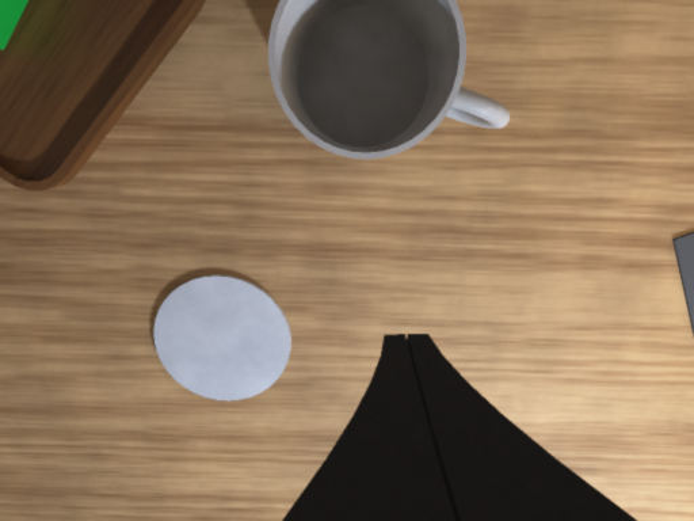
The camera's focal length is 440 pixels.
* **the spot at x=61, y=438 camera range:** 35 centimetres
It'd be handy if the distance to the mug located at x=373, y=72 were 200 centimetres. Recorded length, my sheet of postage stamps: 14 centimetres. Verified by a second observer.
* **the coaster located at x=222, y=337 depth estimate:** 32 centimetres
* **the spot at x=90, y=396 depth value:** 34 centimetres
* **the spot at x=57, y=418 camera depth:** 35 centimetres
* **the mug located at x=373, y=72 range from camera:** 27 centimetres
